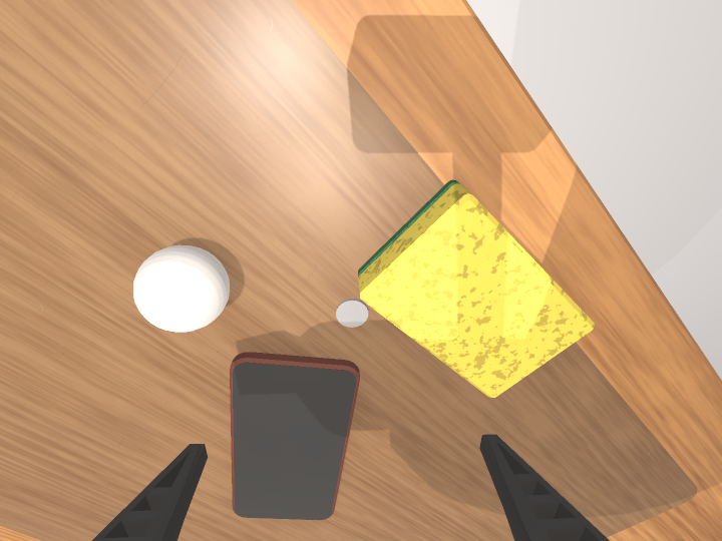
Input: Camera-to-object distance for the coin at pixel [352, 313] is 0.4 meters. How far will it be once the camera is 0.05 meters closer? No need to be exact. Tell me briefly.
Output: Going by the figure you gave, it's 0.35 meters.
